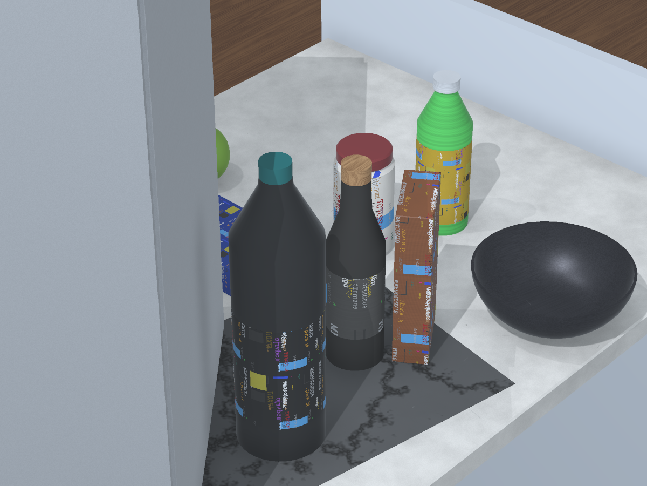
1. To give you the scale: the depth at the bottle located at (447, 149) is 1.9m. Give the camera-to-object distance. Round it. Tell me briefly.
1.9m from the camera.
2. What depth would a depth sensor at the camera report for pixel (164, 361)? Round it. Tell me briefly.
1.4m from the camera.
